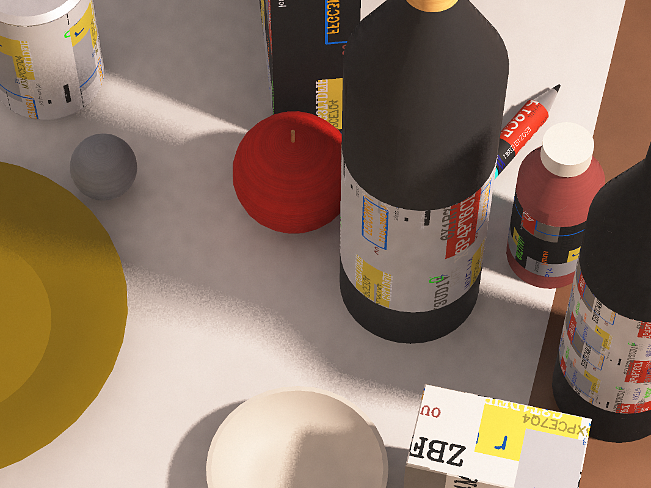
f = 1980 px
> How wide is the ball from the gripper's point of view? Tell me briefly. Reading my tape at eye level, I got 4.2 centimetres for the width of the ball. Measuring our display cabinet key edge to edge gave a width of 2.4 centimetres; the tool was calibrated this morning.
4.2 centimetres
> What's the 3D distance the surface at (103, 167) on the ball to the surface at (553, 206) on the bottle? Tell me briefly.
It comes to 28.4 centimetres.
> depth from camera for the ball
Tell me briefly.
The camera is 123.5 centimetres from the ball.
